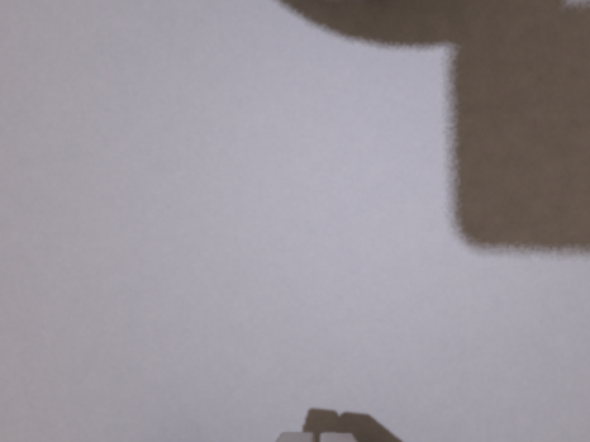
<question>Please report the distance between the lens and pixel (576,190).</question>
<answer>4.4 inches</answer>
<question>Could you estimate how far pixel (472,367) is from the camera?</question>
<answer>4.8 inches</answer>
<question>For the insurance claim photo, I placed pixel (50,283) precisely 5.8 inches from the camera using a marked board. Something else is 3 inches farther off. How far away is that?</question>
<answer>8.8 inches</answer>
